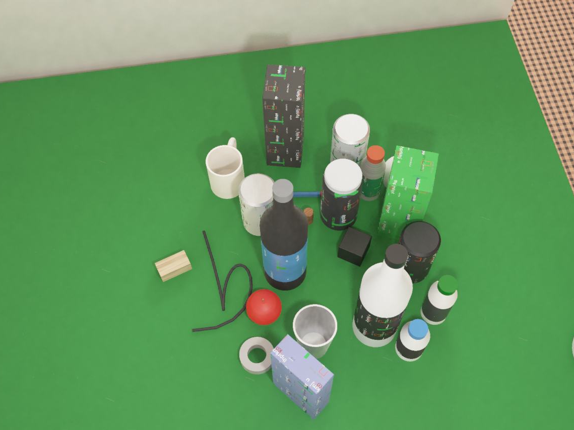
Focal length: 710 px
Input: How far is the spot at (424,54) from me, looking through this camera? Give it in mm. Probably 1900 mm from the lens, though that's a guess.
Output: 1499
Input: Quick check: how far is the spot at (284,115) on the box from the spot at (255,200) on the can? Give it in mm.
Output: 157
